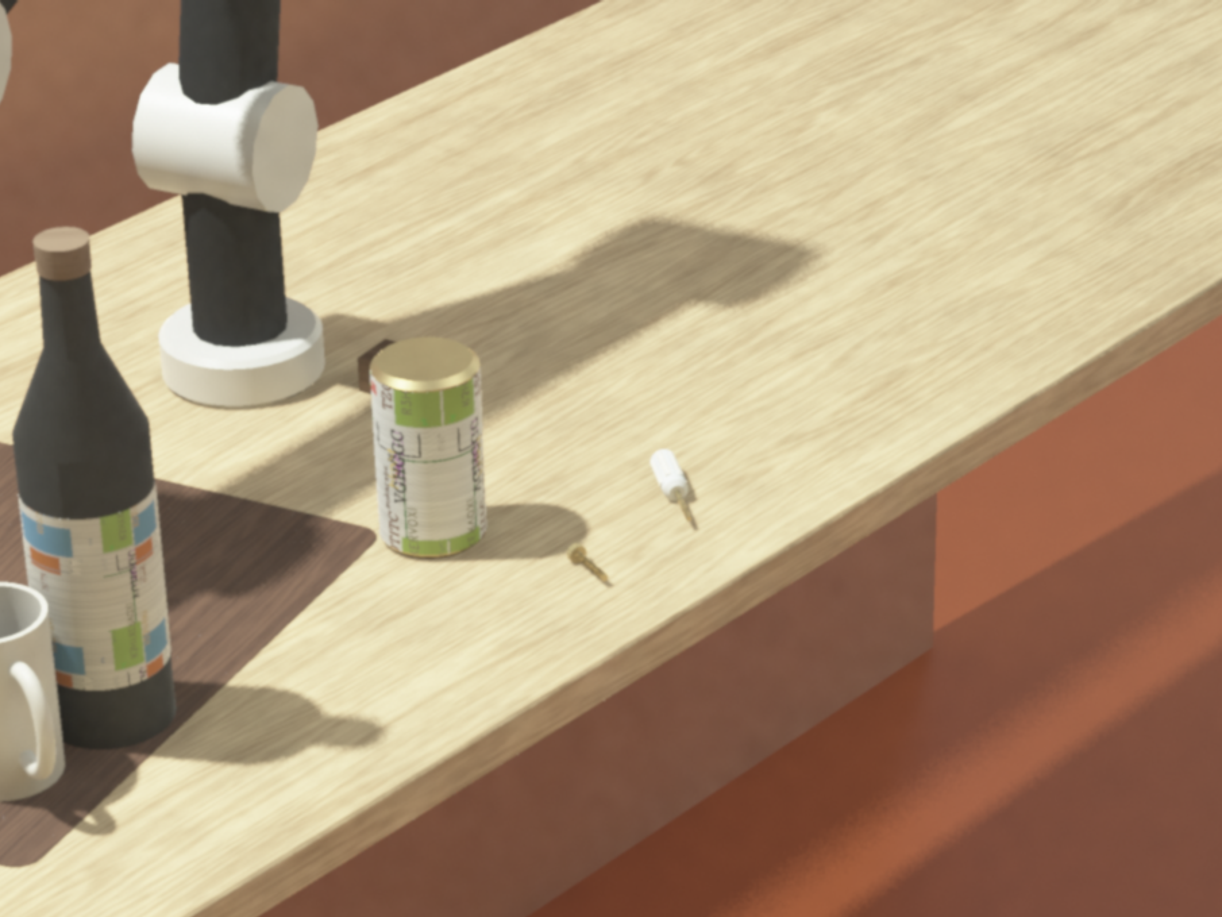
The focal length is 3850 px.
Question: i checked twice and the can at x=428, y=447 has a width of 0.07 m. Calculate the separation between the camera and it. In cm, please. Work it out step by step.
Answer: True size ≈ 7.0 cm (from the question)
Endpoints: (376, 450), (482, 445)
Size in pixels = √((482 − 376)² + (450 − 445)²) = 106 px
Depth = focal length × true size ÷ size in pixels = 3850 × 7.0 ÷ 106 = 254.2 cm
